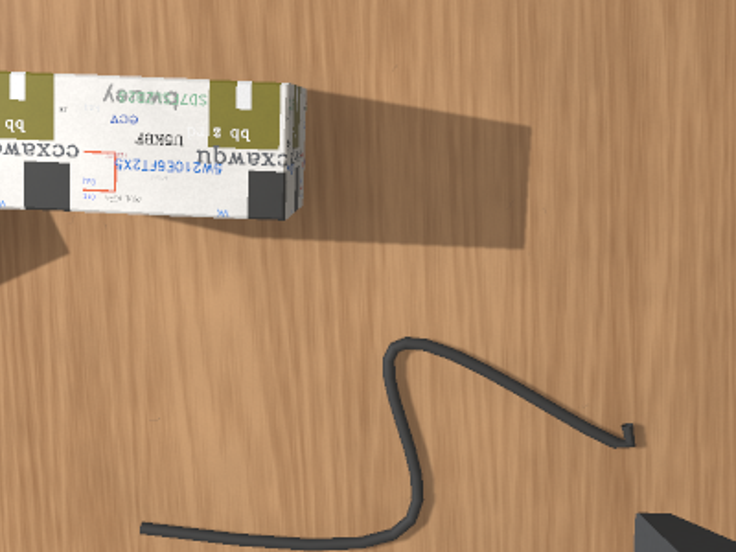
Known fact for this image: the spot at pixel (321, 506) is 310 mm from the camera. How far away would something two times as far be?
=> 620 mm
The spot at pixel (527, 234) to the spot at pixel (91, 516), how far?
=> 147 mm
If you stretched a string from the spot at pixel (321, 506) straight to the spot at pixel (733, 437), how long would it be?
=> 117 mm
